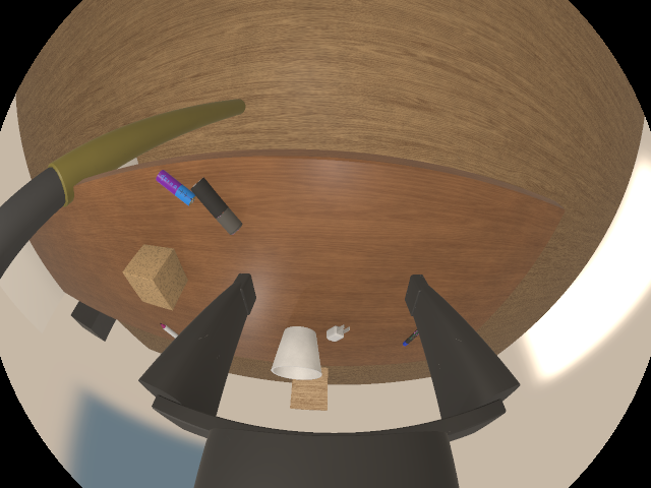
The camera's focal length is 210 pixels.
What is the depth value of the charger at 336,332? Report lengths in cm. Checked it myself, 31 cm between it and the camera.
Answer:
31 cm.
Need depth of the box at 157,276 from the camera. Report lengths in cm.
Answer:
Approximately 19.2 cm.
